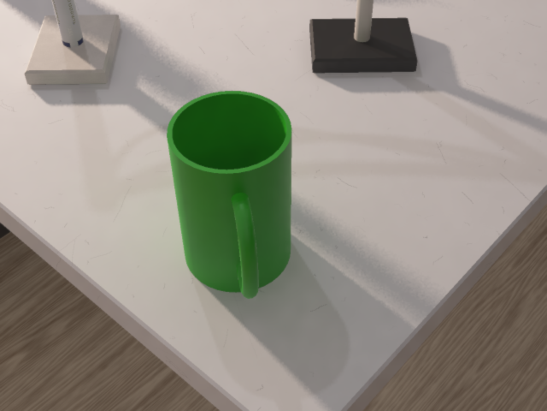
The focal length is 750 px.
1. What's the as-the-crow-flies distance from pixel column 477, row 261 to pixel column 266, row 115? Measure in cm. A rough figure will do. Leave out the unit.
18
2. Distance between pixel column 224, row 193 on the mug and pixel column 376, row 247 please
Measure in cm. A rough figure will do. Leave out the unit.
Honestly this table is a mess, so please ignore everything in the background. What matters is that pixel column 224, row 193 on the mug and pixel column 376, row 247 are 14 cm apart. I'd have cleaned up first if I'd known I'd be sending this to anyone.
14
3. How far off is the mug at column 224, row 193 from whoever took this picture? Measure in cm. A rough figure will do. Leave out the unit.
43
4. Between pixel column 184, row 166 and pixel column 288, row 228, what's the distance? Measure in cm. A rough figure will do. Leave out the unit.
9
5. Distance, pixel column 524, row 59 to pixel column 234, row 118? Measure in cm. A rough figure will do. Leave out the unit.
32
